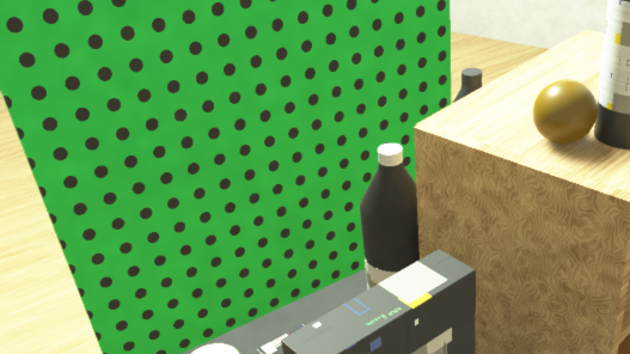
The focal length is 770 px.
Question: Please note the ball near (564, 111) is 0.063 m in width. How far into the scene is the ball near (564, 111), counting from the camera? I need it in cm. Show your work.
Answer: Actual size ≈ 6.3 cm, as given
Edges: (541, 135), (588, 88)
Size in pixels = √((588 - 541)² + (135 - 88)²) = 66 px
Distance from the camera = focal length · actual size / size in pixels = 770 · 6.3 / 66 = 73.5 cm
